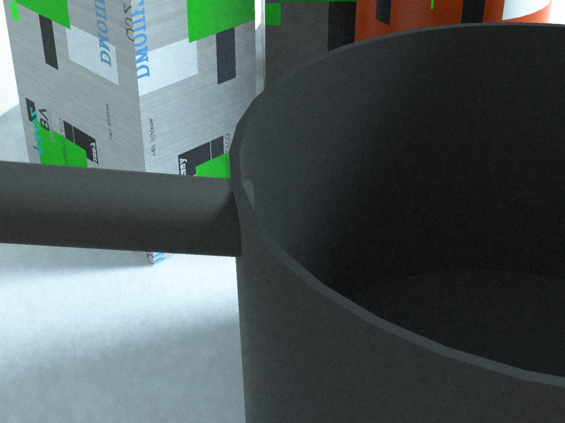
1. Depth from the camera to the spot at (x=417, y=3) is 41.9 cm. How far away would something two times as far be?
83.8 cm
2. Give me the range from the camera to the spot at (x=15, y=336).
39.9 cm
